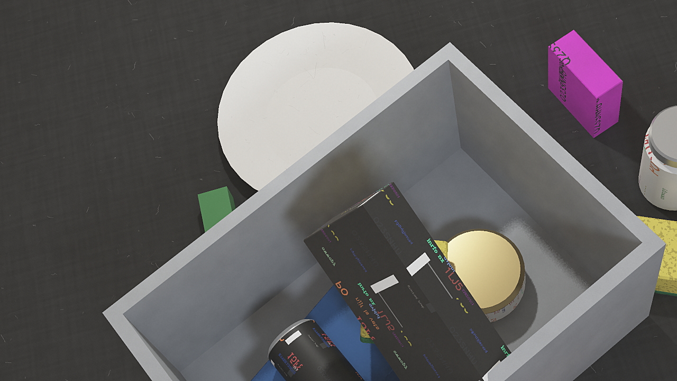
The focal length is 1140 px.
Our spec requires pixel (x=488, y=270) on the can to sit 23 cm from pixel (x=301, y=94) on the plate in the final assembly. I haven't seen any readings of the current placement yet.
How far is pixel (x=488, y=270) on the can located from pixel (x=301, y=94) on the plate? 29.3 cm.
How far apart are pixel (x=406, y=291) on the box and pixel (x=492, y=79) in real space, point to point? 37.3 cm.
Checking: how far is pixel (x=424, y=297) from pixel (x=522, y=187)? 23.8 cm.
